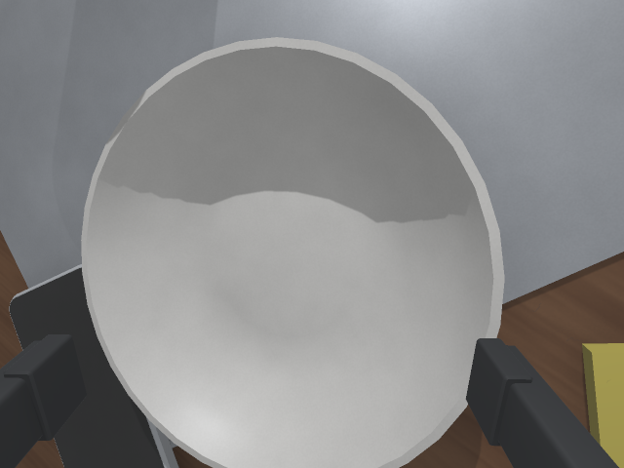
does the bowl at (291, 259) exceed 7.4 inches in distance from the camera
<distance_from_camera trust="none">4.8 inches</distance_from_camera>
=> No.
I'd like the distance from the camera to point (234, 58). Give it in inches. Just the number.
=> 5.1
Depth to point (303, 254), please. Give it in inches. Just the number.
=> 6.2
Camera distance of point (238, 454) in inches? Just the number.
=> 5.8
